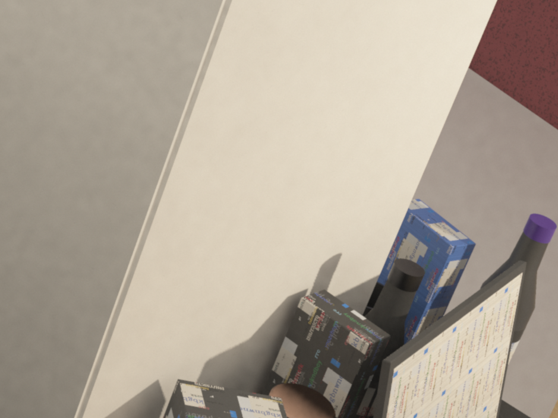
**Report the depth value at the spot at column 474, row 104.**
4.79 m.

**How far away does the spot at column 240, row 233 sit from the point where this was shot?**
1.51 m.

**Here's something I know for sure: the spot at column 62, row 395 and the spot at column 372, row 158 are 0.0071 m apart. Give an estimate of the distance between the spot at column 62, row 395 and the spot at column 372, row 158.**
It looks closer to 0.38 m, so I'd double-check that 0.0071 m.

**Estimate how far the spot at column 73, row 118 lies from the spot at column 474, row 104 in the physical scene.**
3.47 m.

